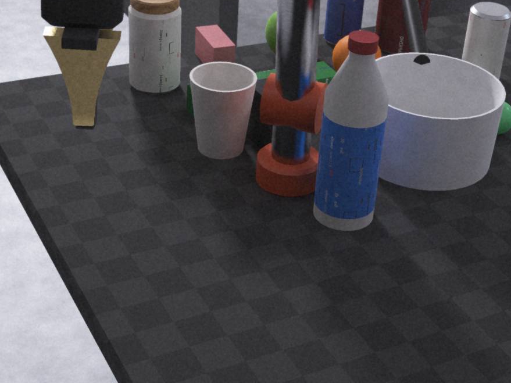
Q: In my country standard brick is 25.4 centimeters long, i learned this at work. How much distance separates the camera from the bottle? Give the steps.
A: True size ≈ 6.4 cm
Opposite edges: (321, 126), (383, 134)
Size in the image = √((383 − 321)² + (134 − 126)²) = 63 px
Focal length ≈ 1020 px
Distance from the camera = focal length × true size ÷ size in the image = 1020 × 6.4 ÷ 63 = 103.6 cm
